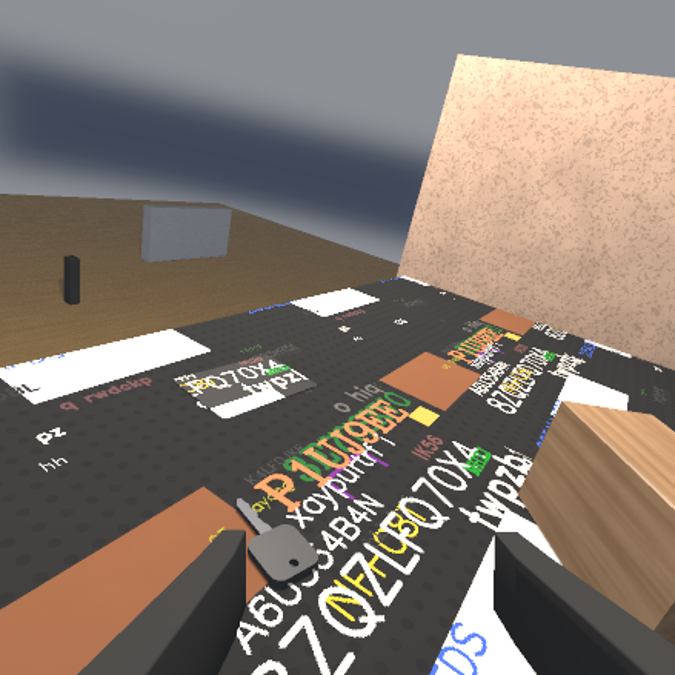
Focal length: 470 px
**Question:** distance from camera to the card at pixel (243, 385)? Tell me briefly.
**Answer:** The range from the camera to the card at pixel (243, 385) is 12.4 in.

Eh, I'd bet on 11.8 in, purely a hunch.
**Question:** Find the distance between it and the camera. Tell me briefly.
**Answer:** The z-distance from the camera to the card at pixel (243, 385) is 12.4 in.

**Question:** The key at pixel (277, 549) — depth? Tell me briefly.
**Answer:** The distance from the camera to the key at pixel (277, 549) is 7.5 in.

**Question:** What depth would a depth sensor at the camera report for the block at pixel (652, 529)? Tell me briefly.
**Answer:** The depth of the block at pixel (652, 529) is 7.1 in.

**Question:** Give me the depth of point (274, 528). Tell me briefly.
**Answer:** Relative to the camera, point (274, 528) sits at a depth of 7.9 in.

